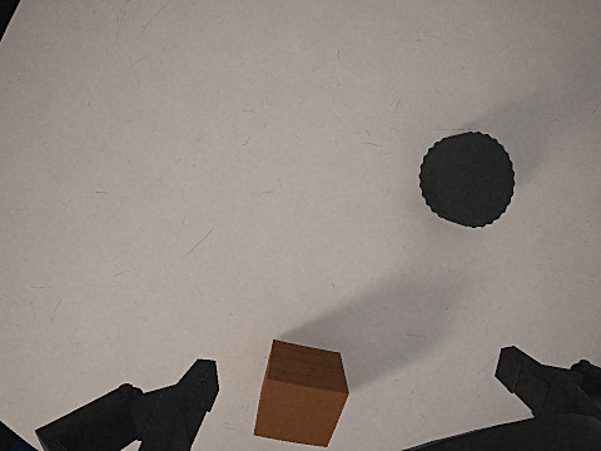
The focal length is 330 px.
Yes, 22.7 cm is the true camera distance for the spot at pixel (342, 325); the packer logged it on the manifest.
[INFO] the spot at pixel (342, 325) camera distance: 22.7 cm
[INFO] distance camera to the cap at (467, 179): 18.3 cm
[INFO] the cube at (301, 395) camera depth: 18 cm
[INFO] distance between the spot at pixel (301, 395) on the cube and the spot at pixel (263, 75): 20.4 cm
